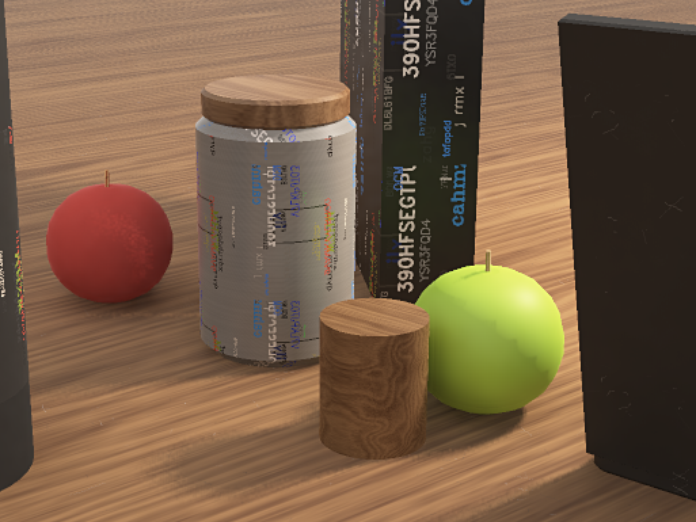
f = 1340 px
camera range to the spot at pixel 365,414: 0.599 meters
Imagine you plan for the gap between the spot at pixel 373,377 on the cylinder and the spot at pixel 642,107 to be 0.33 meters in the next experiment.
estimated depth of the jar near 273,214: 0.675 meters
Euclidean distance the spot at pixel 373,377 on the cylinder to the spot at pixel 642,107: 0.175 meters
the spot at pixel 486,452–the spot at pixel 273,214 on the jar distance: 0.161 meters
